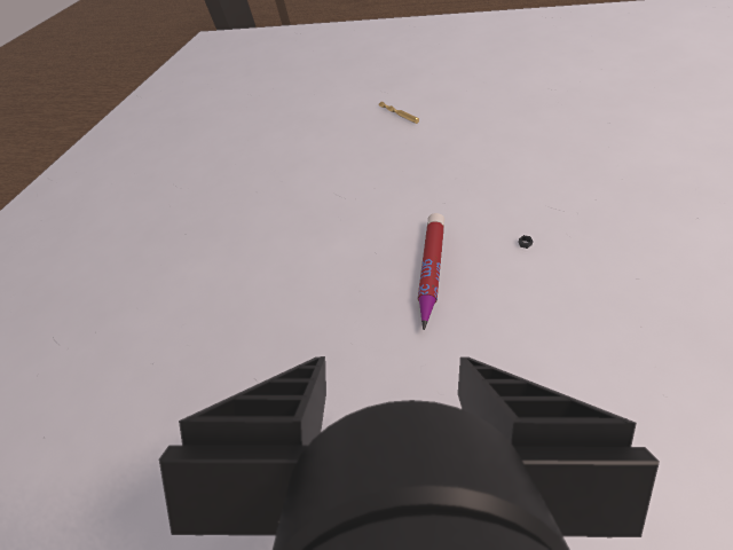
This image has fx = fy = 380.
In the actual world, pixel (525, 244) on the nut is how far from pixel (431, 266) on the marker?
approximately 8.2 cm

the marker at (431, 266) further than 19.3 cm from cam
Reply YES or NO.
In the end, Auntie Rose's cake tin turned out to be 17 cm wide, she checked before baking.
YES

